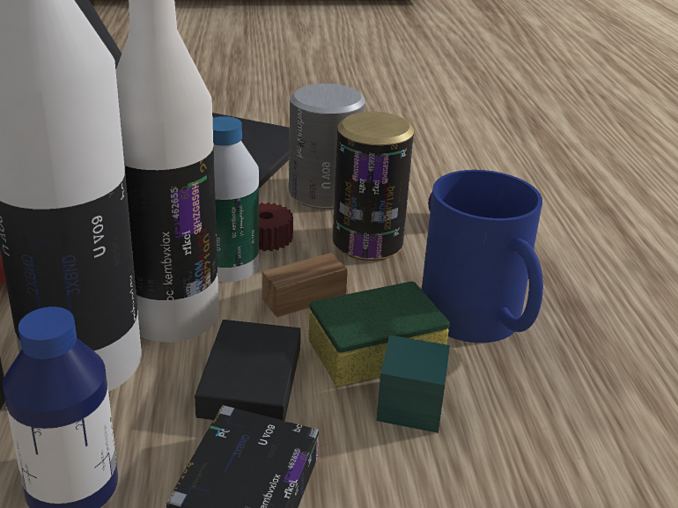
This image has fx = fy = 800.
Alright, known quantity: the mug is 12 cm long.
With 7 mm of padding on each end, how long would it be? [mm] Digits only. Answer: 134
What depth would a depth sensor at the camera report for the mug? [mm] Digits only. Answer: 522
